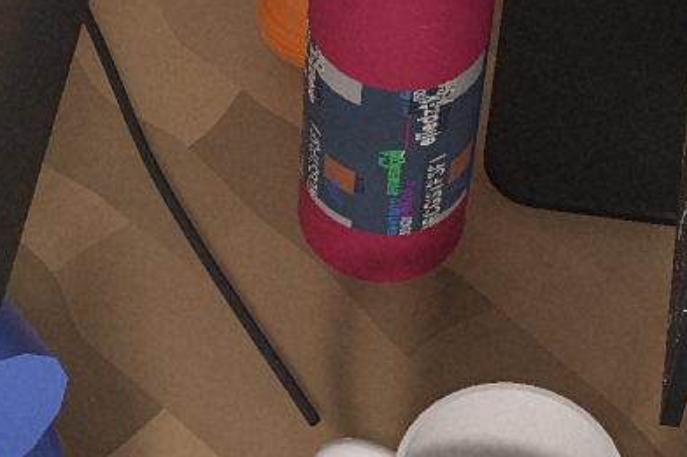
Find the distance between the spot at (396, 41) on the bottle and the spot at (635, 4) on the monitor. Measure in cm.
26.1
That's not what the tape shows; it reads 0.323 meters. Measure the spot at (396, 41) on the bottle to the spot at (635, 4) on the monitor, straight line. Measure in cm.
32.3
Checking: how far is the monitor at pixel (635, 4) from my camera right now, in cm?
176.4
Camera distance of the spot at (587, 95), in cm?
172.8
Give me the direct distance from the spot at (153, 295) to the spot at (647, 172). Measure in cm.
28.7
